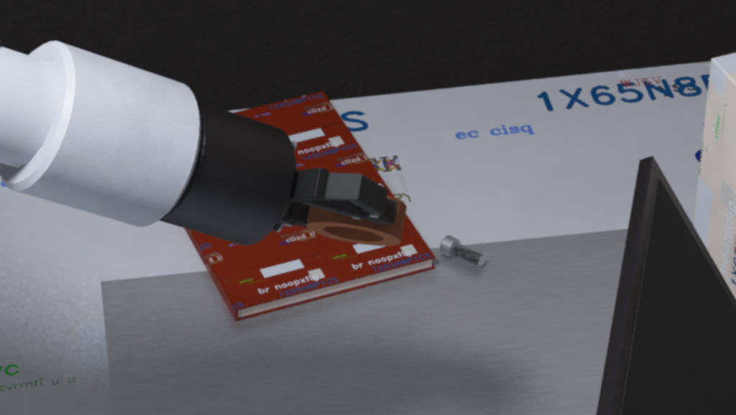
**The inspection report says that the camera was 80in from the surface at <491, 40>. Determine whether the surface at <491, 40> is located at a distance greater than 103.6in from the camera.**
No.

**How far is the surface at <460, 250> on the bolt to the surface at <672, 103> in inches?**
9.9in.

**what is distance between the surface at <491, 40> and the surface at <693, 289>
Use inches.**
30.1in.

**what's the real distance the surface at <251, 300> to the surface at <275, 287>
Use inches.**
0.8in.

